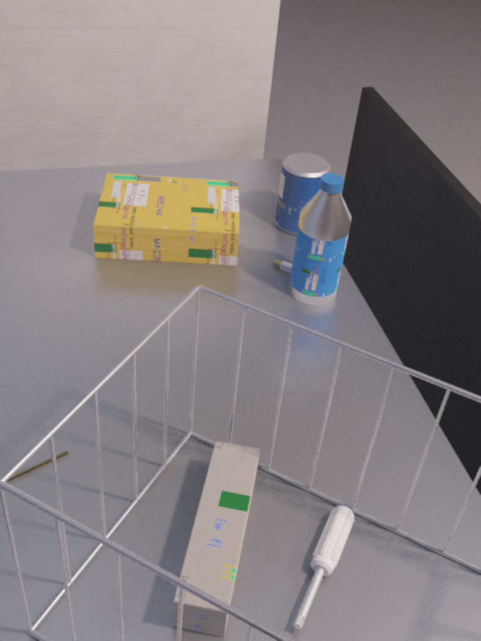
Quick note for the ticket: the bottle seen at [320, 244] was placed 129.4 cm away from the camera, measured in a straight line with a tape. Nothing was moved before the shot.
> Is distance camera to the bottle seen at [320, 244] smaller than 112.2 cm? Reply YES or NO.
NO
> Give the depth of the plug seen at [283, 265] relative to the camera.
145.1 cm
